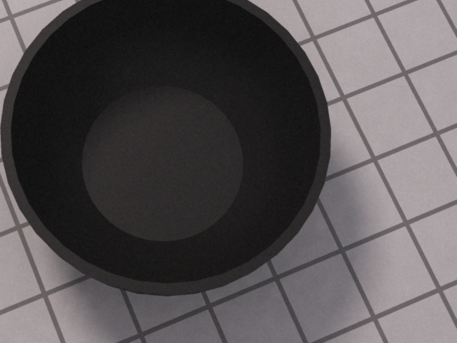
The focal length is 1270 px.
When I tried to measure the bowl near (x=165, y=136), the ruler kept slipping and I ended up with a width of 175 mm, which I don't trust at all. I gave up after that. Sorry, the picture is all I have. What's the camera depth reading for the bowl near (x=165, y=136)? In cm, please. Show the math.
Real size: about 9.4 cm
Opposite edges: (50, 21), (280, 251)
Size in pixels = sqrt((280 - 50)^2 + (251 - 21)^2) = 325 px
Depth = focal length * real size / size in pixels = 1270 * 9.4 / 325 = 36.7 cm
